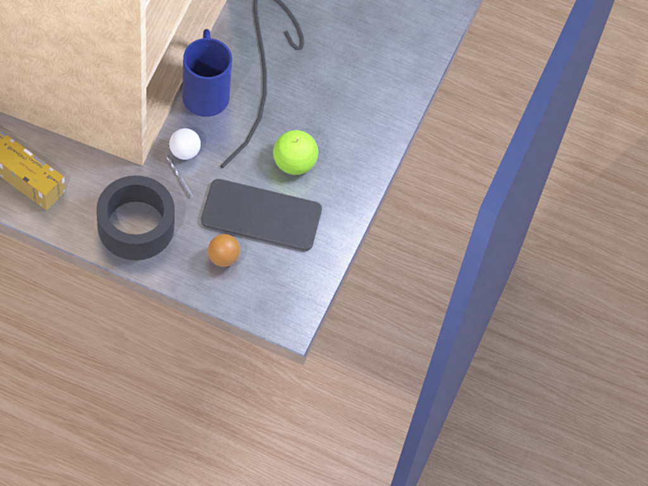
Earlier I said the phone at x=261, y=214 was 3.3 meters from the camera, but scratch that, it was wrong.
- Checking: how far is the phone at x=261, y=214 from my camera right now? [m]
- 2.54 meters
